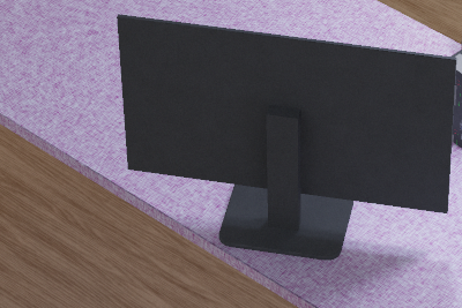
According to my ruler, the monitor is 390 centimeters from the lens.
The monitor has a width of 57 centimeters.
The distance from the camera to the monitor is 390 centimeters.
